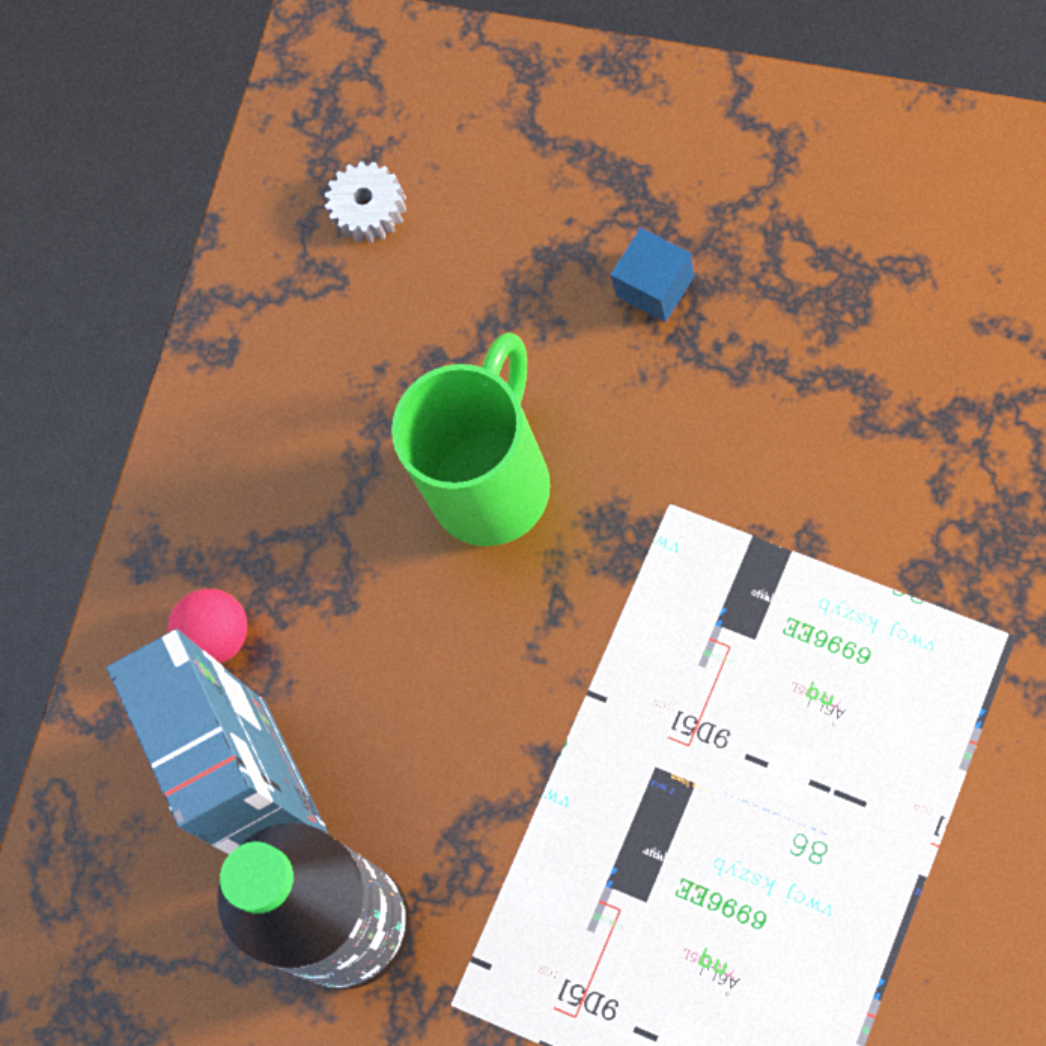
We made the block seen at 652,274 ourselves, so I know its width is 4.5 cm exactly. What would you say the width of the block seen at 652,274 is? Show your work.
Actual size = 4.5 cm (as stated)
So the width is 4.5 cm.
